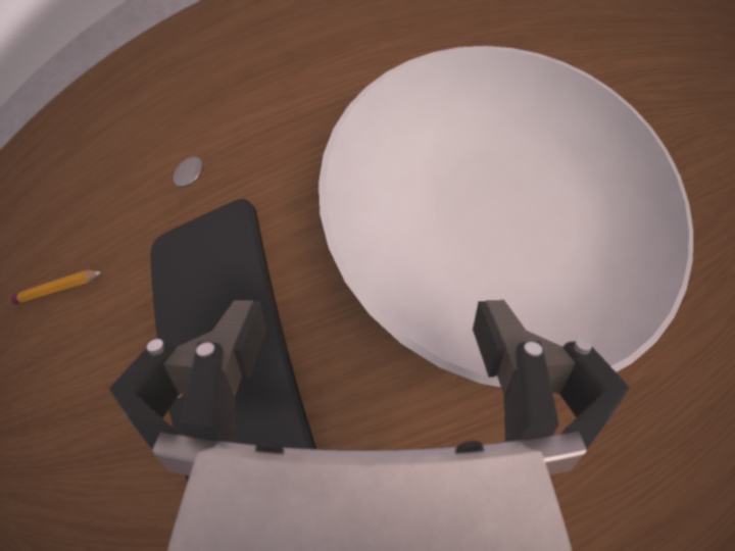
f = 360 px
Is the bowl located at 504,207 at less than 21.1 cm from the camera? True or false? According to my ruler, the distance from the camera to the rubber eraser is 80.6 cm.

True.

